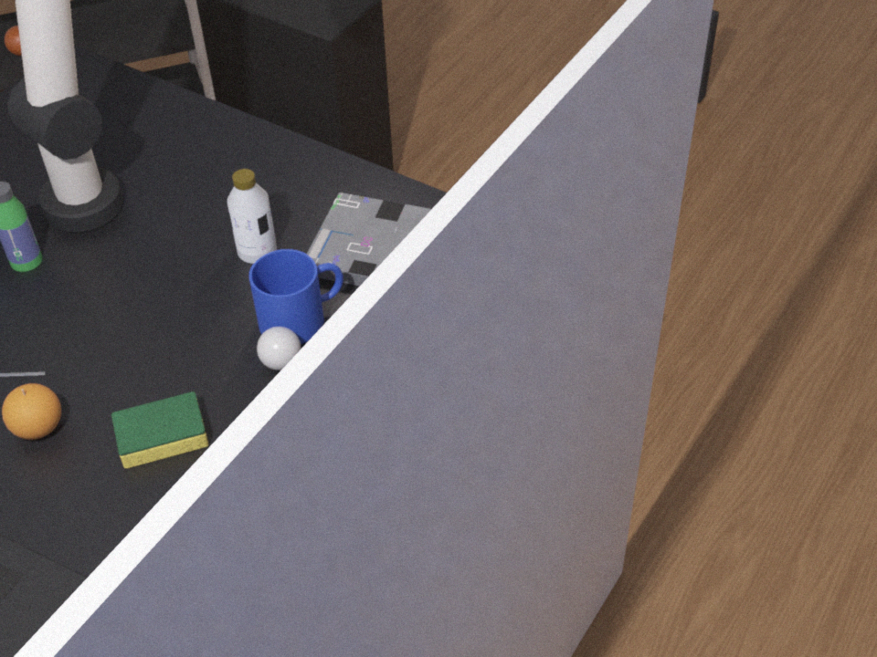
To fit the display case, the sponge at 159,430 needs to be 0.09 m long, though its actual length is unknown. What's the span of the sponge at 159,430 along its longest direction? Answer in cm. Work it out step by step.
Distance from the camera ~ 150.0 cm
Endpoints: (116, 441), (201, 418)
Size in pixels = sqrt((201 - 116)**2 + (441 - 418)**2) = 88 px
Focal length ~ 1220 px
Actual size = distance from the camera * size in pixels / focal length = 150.0 * 88 / 1220 = 10.8 cm
